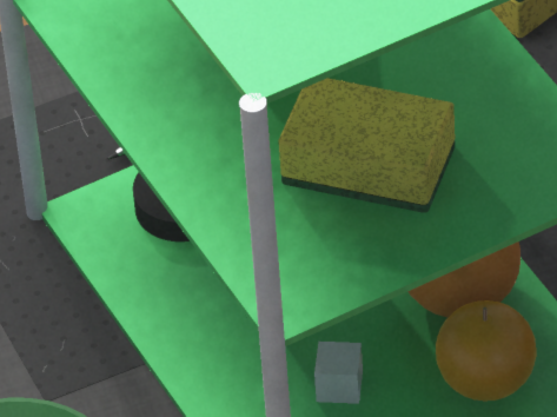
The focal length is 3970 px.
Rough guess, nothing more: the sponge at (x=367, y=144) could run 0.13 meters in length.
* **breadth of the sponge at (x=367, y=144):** 0.07 meters.
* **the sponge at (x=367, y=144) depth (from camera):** 2.32 meters.
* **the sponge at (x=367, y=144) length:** 0.1 meters.
